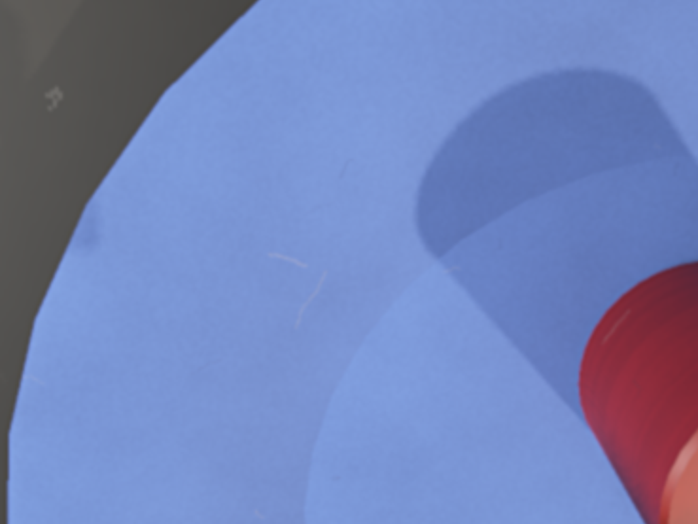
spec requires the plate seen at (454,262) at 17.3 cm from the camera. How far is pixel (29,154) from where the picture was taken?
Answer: approximately 16.7 cm
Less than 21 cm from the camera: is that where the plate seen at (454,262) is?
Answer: yes
